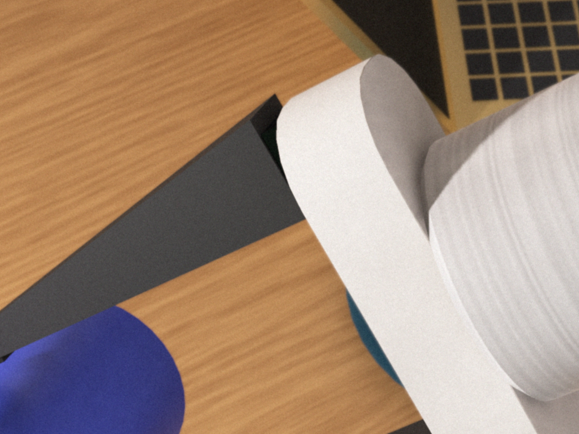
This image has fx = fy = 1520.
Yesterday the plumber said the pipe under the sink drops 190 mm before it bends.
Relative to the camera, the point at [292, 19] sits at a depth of 964 mm.
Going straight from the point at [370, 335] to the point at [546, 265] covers 493 mm.
